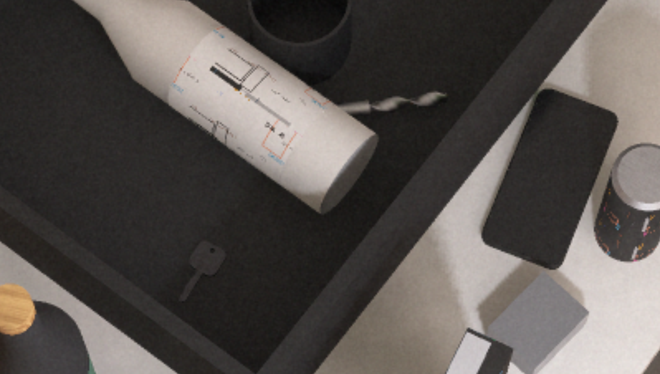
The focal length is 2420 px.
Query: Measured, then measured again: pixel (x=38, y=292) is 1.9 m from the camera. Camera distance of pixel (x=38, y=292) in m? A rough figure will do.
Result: 1.9
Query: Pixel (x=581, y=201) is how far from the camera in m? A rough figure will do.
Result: 1.9
